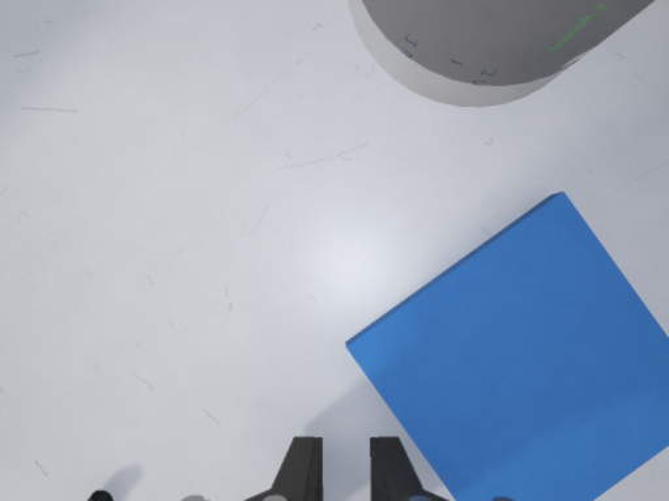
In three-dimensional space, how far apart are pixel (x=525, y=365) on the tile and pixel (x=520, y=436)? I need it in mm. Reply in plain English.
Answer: Straight line: 18 mm.
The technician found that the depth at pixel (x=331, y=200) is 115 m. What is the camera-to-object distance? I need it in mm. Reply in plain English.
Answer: That 115 m doesn't fit this picture. I'd estimate 115 mm.
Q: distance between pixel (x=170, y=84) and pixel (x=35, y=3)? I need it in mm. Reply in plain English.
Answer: They're about 42 mm apart.
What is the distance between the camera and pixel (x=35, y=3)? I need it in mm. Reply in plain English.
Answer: Maybe 115 mm.
